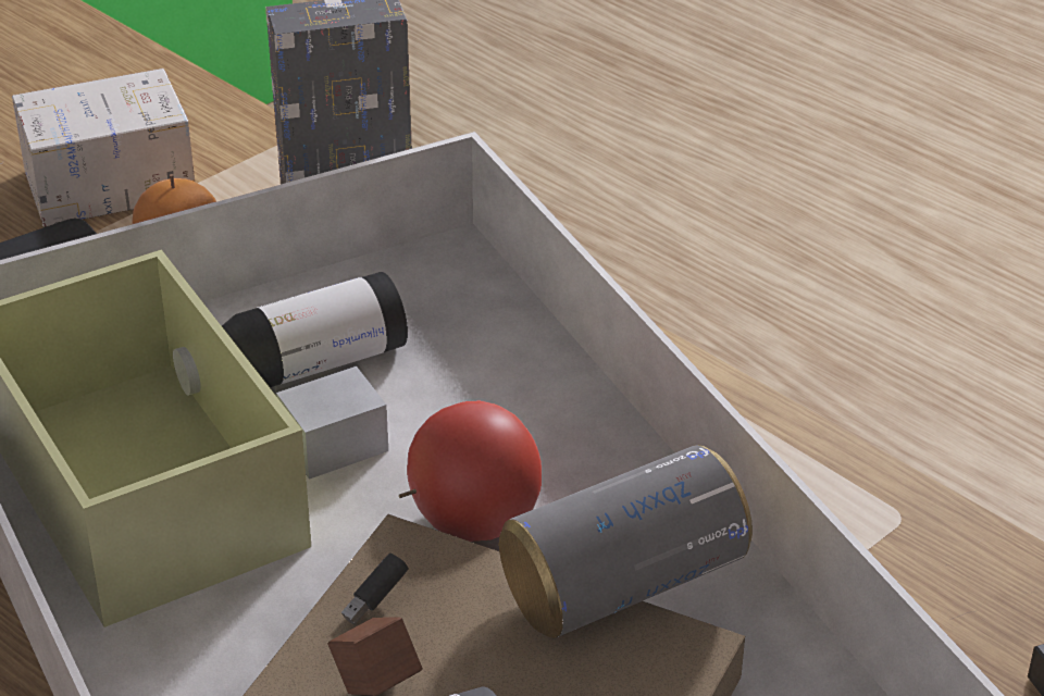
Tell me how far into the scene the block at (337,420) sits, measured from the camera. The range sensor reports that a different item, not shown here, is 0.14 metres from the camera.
1.218 metres.
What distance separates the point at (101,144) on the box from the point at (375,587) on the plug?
0.479 metres.
